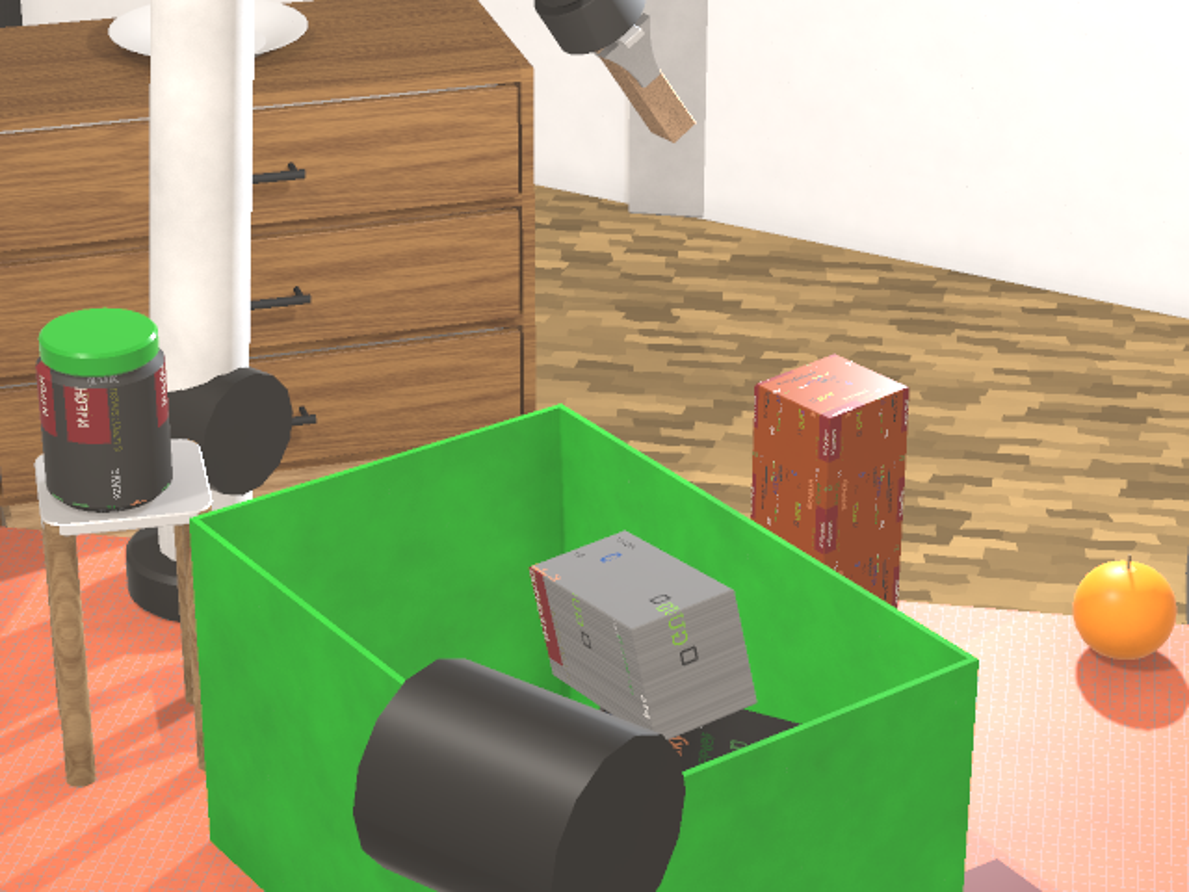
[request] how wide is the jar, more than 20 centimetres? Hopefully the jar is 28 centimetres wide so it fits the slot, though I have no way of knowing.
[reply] no
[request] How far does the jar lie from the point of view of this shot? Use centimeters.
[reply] 176
